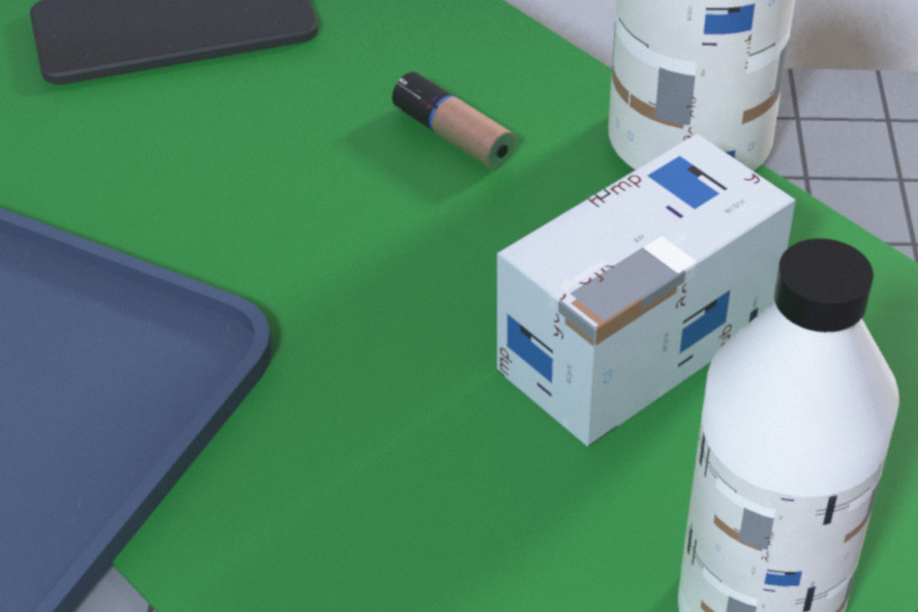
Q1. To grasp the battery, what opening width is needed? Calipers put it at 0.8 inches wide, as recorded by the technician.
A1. 0.8 inches

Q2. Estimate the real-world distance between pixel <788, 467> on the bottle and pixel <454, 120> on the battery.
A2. 13.8 inches

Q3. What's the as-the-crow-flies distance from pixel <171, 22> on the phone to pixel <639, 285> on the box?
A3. 14.4 inches

